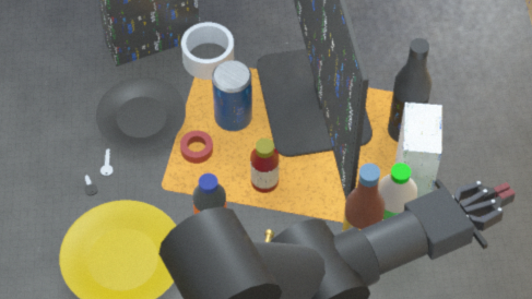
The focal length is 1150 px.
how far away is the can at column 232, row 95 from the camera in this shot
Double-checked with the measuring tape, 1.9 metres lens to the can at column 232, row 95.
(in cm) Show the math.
Depth = 190.0 cm (your figure)
There's nothing to calculate: the depth is 190.0 cm.
